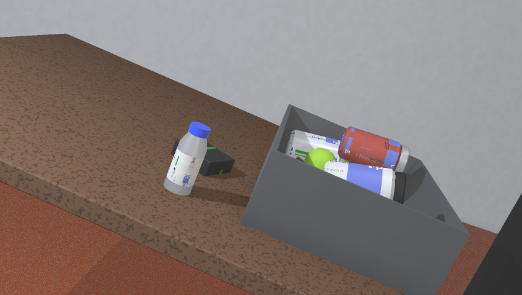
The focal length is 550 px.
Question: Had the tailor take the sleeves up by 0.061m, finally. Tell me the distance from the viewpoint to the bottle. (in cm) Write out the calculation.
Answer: Real size ~ 11.0 cm
Edge pixels: (174, 193), (202, 123)
Size in the image = sqrt((202 - 174)**2 + (193 - 123)**2) = 75 px
Depth = focal length * real size / size in the image = 550 * 11.0 / 75 = 80.7 cm
